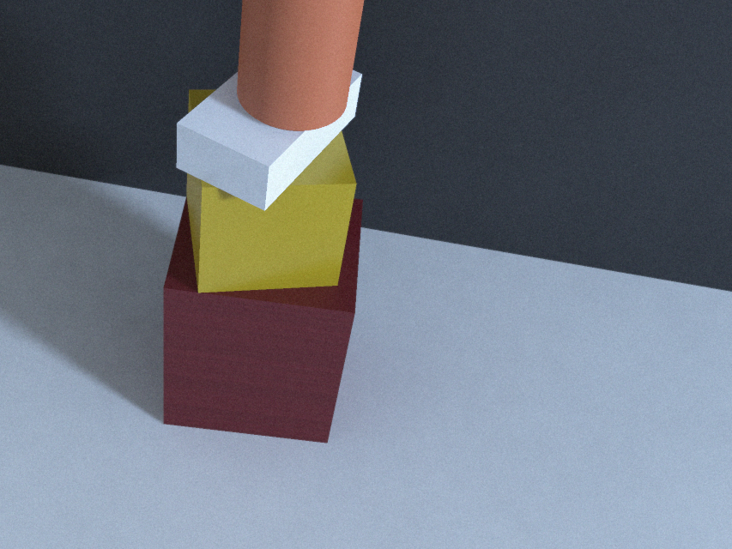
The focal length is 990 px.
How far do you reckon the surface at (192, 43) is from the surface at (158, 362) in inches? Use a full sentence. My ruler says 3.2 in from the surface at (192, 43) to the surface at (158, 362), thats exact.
A string stretched from the surface at (192, 43) to the surface at (158, 362) would measure 3.2 in.
